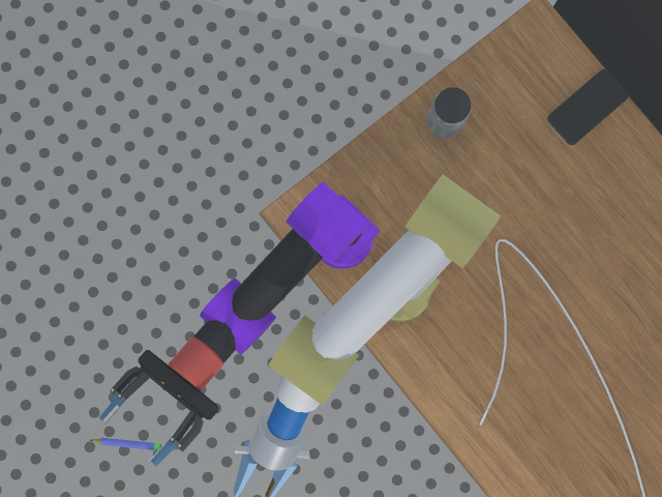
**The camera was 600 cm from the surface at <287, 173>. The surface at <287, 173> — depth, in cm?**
600 cm.

